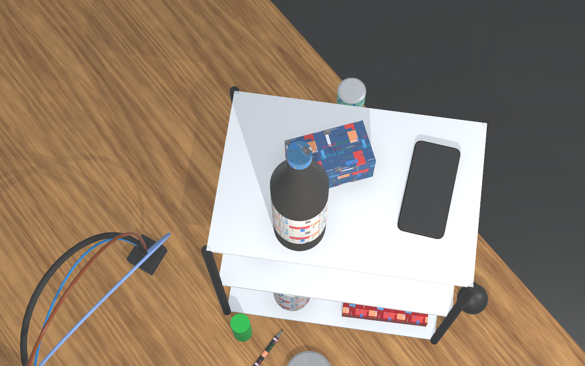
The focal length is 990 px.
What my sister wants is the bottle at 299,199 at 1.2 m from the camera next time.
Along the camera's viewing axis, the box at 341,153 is 1.41 m out.
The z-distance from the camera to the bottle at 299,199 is 1.24 m.
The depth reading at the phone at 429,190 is 1.45 m.
